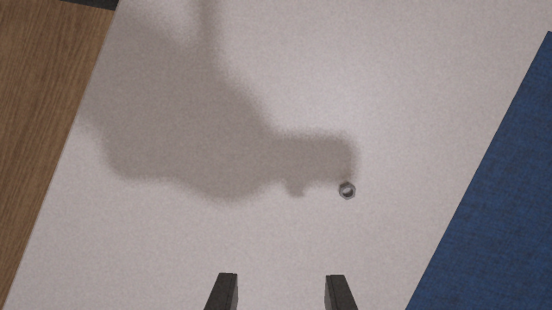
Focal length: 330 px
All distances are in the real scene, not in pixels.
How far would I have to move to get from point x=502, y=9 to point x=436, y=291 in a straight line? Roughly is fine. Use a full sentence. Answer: Point x=502, y=9 and point x=436, y=291 are 0.19m apart.
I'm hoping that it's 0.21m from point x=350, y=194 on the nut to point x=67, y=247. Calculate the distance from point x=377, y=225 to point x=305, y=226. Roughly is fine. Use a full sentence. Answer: The Euclidean distance from point x=377, y=225 to point x=305, y=226 measures 0.05m.
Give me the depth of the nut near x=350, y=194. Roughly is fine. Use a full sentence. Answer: The camera is separated from the nut near x=350, y=194 by 0.22m.
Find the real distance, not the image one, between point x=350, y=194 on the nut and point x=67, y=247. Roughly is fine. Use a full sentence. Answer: The Euclidean distance from point x=350, y=194 on the nut to point x=67, y=247 measures 0.2m.
